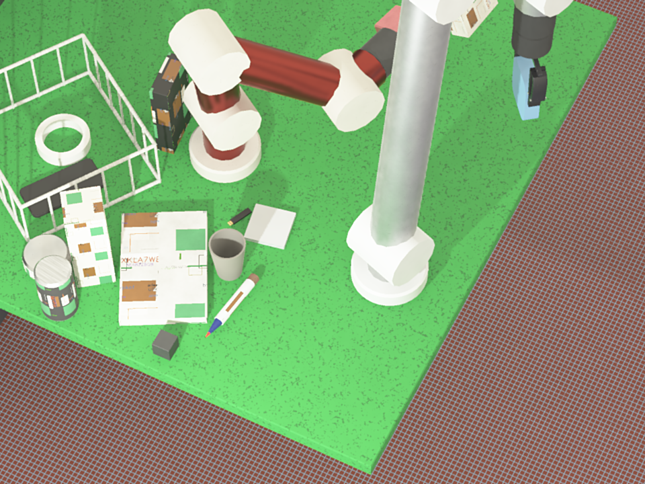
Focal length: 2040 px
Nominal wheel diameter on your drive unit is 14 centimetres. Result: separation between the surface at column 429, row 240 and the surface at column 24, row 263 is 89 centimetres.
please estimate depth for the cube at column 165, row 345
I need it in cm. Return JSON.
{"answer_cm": 436}

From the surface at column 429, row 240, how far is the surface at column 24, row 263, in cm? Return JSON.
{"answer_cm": 89}

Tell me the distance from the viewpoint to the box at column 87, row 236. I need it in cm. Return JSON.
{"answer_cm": 433}

